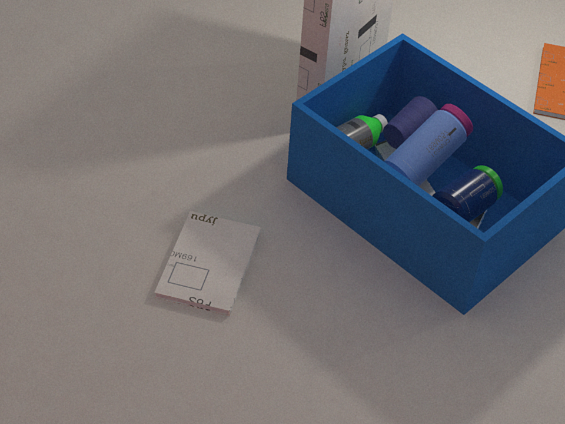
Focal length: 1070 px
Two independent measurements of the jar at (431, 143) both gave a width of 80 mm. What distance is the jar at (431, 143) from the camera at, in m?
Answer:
2.04 meters
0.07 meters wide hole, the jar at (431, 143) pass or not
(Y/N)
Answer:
N
